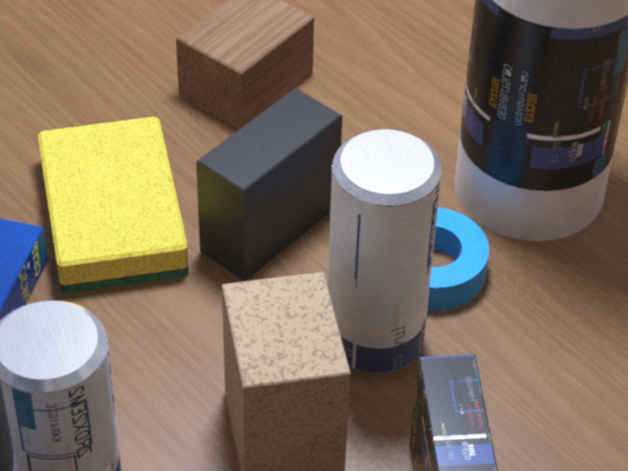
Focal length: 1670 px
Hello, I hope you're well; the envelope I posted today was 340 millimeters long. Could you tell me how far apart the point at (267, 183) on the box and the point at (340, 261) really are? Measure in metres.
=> About 0.083 m
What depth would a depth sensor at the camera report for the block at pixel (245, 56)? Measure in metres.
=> About 0.999 m
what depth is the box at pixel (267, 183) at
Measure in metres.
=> About 0.901 m
